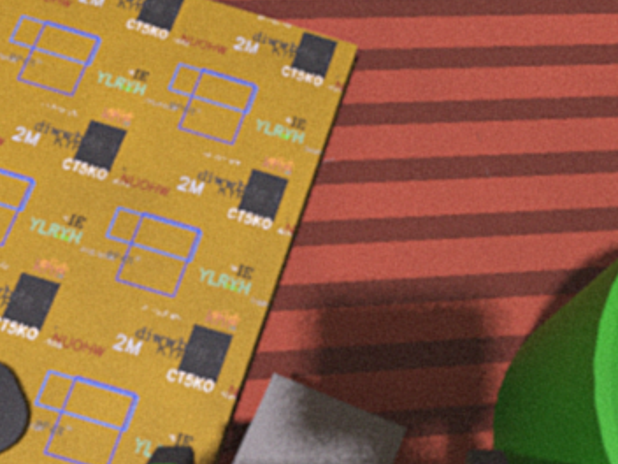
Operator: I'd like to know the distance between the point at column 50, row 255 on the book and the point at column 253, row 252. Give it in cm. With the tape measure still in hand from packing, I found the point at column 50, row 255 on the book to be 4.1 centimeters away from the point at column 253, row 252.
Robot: 4.1cm
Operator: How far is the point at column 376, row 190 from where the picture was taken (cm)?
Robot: 17.2cm
